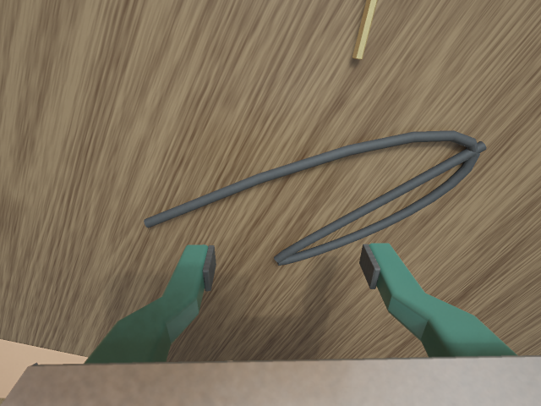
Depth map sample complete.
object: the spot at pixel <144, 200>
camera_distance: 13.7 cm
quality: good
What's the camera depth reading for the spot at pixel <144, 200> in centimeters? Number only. 13.7
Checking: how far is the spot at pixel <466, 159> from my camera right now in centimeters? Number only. 13.5
